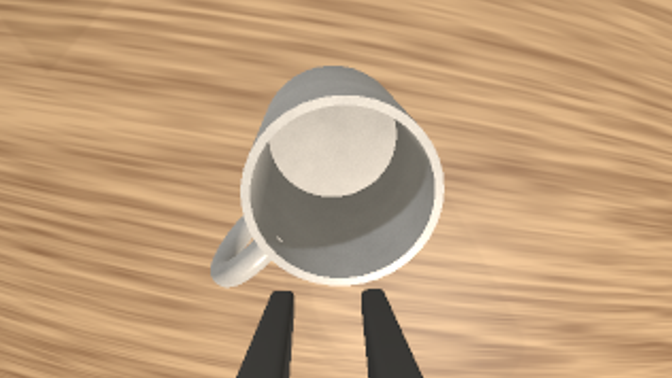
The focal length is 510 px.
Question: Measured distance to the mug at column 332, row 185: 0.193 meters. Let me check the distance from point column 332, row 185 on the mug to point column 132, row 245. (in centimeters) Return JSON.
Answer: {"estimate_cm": 8.9}

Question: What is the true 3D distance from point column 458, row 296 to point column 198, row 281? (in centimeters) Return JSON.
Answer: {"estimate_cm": 11.3}

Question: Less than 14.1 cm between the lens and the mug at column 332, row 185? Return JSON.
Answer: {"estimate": false}

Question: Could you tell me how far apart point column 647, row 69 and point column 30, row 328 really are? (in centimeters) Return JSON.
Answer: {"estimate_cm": 31.3}

